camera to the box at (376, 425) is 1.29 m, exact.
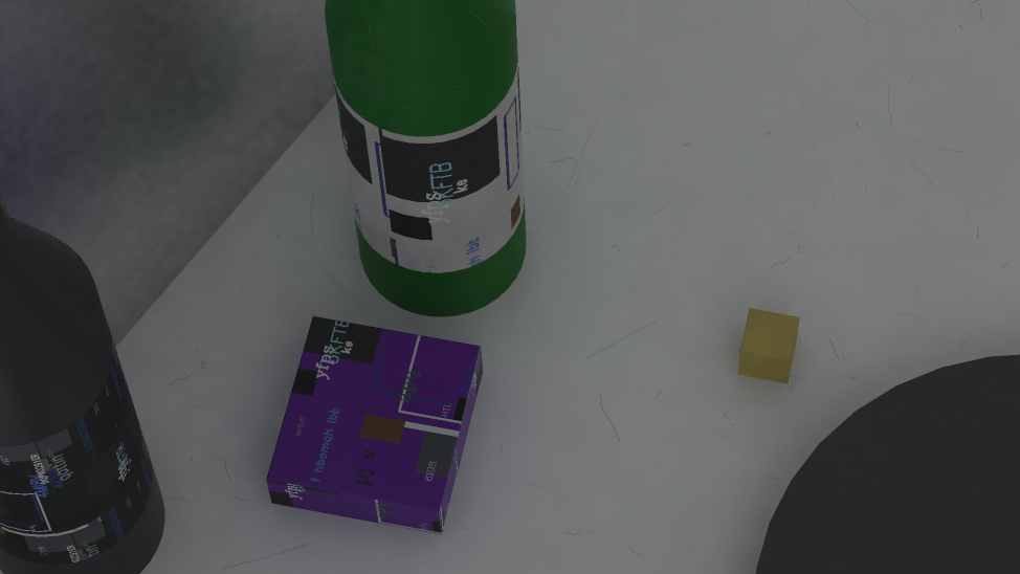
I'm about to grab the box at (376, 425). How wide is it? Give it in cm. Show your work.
Depth: about 129.0 cm (from the question)
Opposite edges: (287, 408), (465, 441)
Apparent span = sqrt((465 - 287)^2 + (441 - 408)^2) = 181 px
Focal length: about 2860 px
Real span = depth * apparent span / focal length = 129.0 * 181 / 2860 = 8.2 cm
